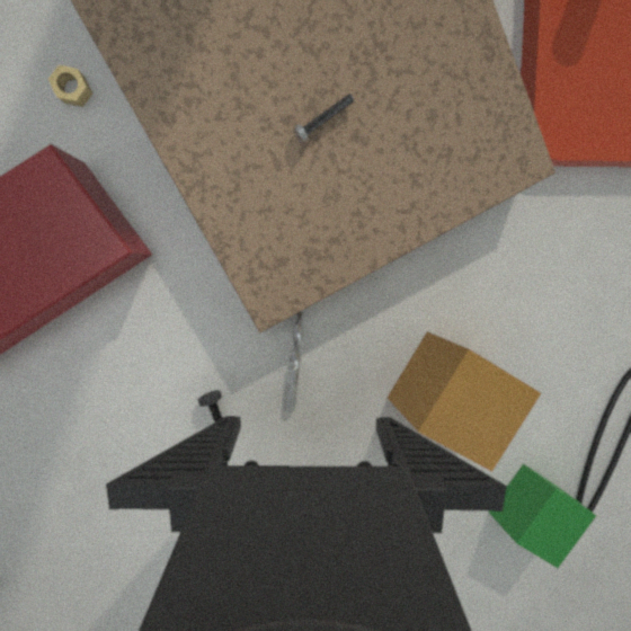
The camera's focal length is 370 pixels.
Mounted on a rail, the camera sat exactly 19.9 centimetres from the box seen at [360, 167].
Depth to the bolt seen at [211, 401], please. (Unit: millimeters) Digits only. 224
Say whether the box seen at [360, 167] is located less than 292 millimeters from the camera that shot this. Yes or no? yes
